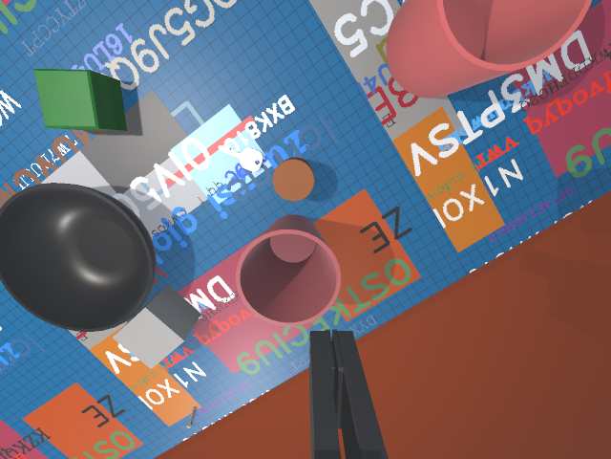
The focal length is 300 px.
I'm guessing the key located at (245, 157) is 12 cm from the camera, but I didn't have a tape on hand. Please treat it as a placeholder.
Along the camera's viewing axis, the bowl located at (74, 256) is 29.3 cm out.
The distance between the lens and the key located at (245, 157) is 27 cm.
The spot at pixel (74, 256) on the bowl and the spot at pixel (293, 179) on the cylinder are 23.2 cm apart.
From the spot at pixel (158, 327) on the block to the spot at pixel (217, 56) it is 23.9 cm.
